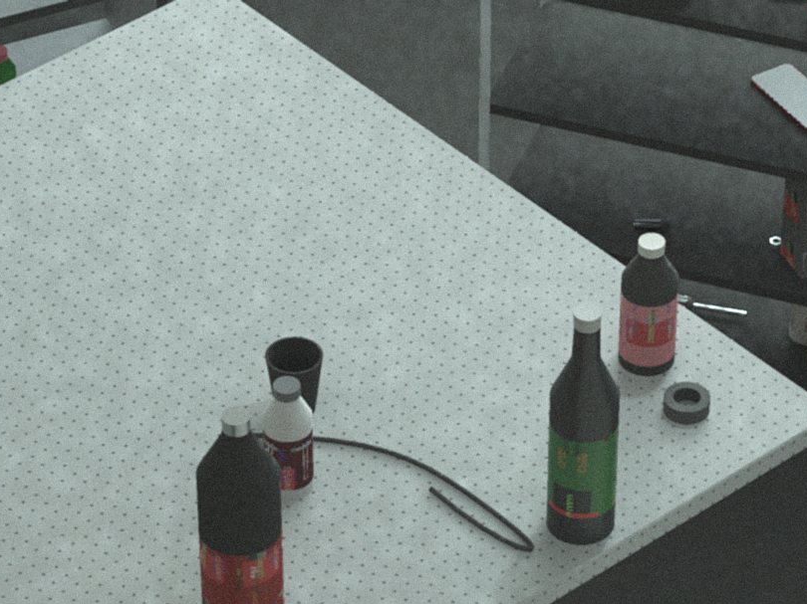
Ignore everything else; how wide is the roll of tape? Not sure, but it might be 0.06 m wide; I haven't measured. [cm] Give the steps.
Depth ≈ 478.2 cm
Endpoints: (664, 403), (709, 403)
Apparent size = 709 − 664 = 45 px
Focal length ≈ 4210 px
Physical size = depth × apparent size ÷ focal length = 478.2 × 45 ÷ 4210 = 5.1 cm
